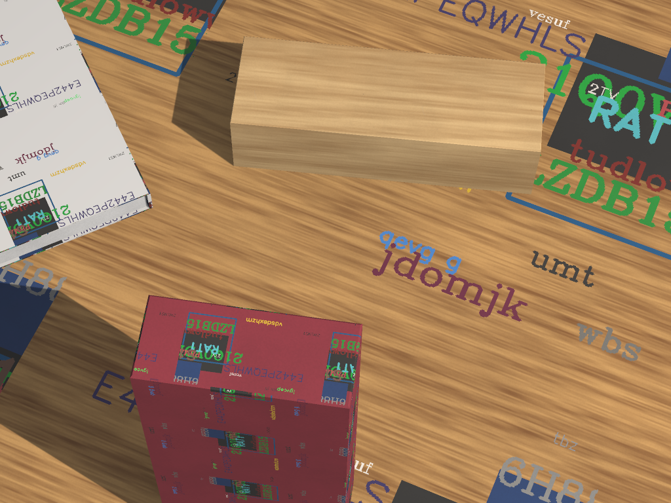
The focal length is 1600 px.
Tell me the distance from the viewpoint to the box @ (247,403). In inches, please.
25.2 in
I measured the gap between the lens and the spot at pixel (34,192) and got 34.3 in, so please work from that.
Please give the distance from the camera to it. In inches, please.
34.3 in
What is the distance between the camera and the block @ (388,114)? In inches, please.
34 in
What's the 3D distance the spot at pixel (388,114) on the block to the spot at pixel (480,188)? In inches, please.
2.8 in
